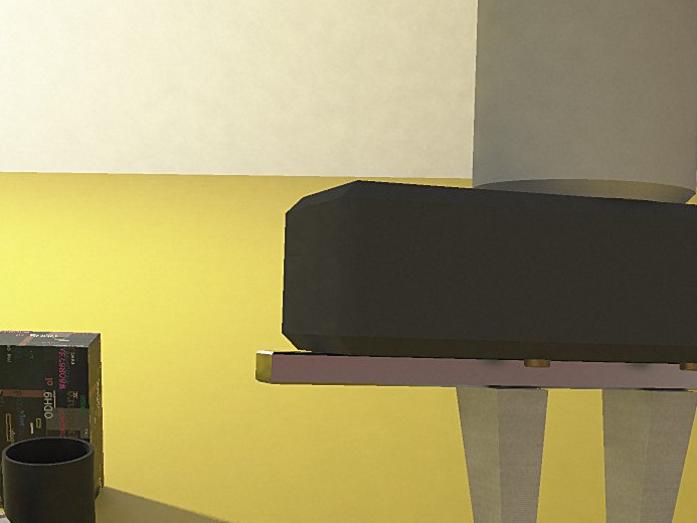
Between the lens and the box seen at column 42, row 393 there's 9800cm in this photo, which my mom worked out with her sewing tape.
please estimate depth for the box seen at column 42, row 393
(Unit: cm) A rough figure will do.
That 9800cm doesn't fit this picture. I'd estimate 131cm.
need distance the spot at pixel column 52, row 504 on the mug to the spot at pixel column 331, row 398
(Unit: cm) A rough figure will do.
64cm
